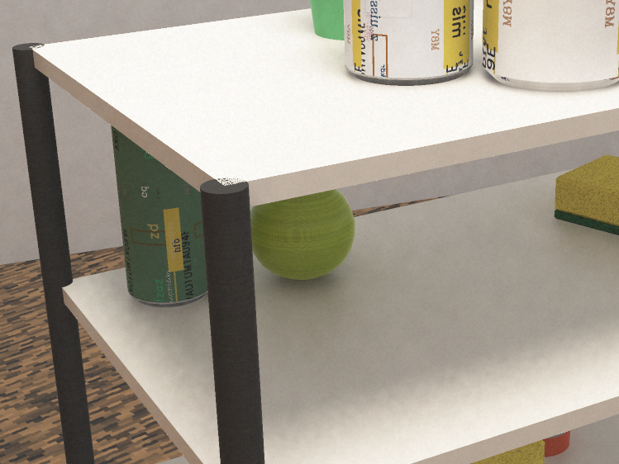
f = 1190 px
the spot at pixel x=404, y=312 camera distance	705mm
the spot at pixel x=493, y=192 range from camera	891mm
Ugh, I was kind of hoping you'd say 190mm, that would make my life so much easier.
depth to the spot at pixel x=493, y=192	891mm
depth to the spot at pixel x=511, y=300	715mm
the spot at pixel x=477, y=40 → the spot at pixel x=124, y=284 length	269mm
